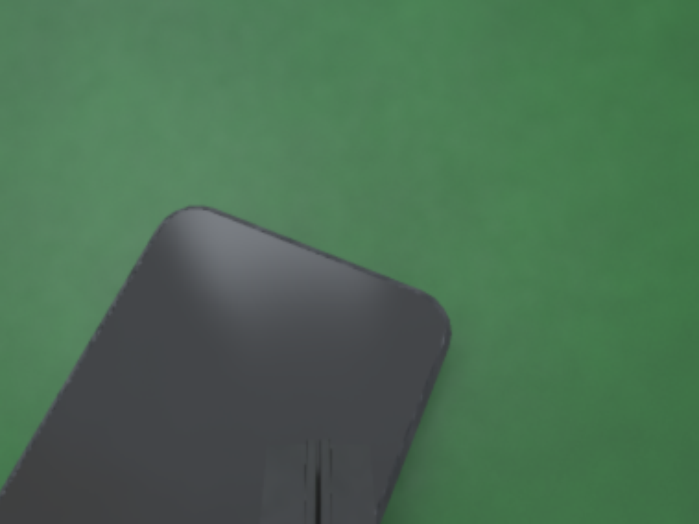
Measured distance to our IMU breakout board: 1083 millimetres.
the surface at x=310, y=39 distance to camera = 195 millimetres
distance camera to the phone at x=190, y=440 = 139 millimetres
